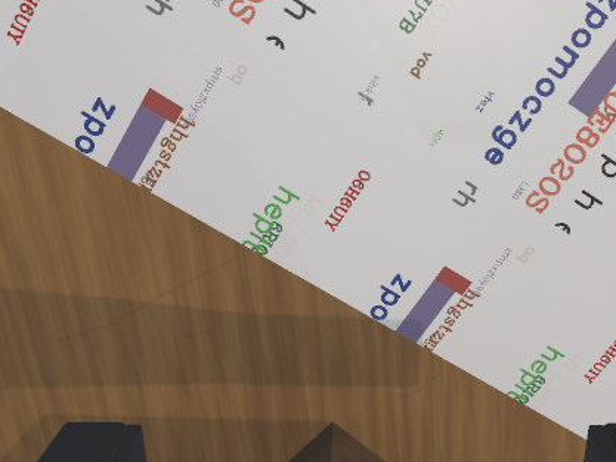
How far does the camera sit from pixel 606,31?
0.101 meters
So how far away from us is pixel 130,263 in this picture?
0.119 meters
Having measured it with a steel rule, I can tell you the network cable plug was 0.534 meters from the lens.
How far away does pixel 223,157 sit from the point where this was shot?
0.111 meters
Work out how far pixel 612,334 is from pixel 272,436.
0.063 meters
